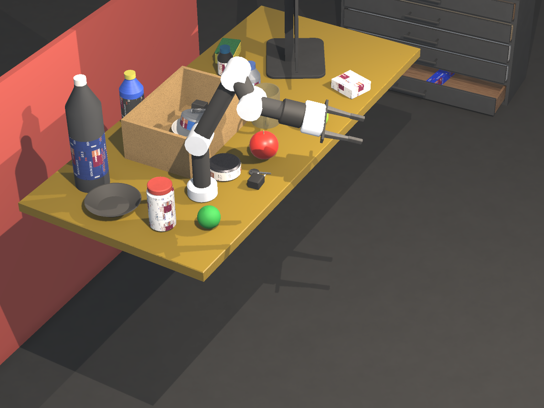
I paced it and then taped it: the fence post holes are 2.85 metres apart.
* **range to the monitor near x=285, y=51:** 3.61 metres
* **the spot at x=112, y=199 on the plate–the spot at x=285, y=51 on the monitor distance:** 0.79 metres
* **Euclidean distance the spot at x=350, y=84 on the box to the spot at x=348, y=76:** 0.04 metres
